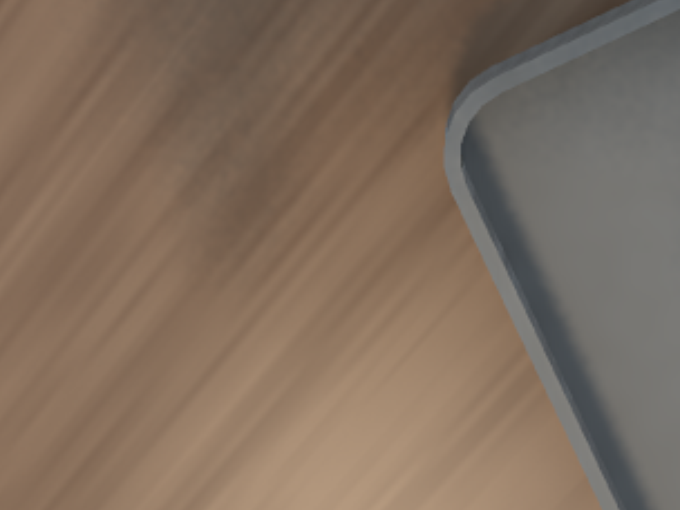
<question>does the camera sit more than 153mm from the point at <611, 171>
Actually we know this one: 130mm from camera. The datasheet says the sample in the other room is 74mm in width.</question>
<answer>no</answer>
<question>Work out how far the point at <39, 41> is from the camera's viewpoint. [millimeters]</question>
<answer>135mm</answer>
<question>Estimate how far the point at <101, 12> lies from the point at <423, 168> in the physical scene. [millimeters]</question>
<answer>40mm</answer>
